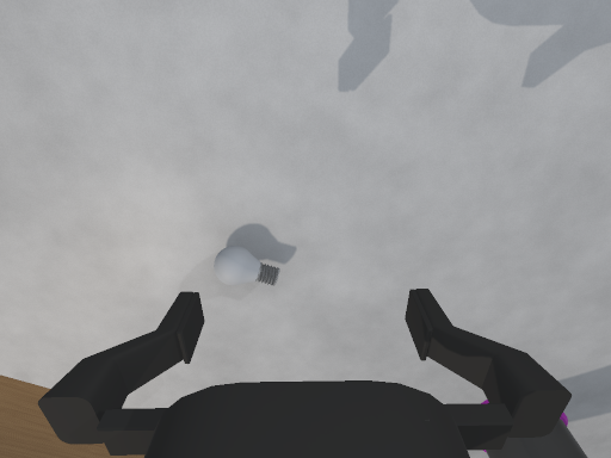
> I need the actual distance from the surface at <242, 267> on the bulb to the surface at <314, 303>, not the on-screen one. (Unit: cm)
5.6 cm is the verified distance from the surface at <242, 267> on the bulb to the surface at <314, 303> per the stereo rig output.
5.6 cm
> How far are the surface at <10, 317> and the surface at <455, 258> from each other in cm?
25.7 cm
